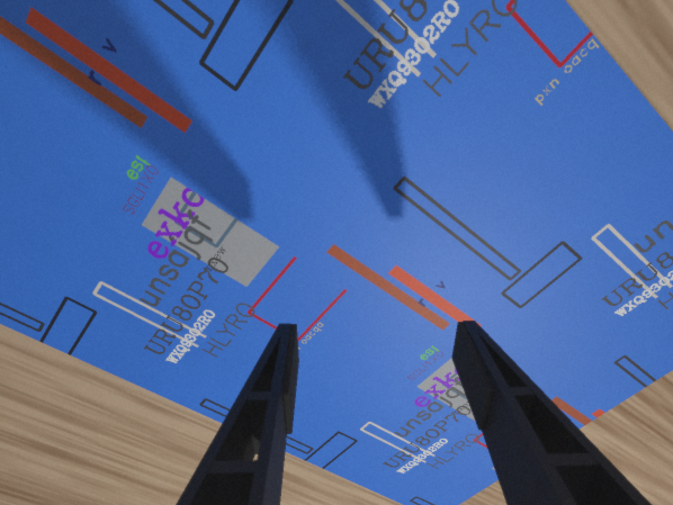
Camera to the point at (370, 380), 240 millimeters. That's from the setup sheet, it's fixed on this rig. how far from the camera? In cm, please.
24 cm
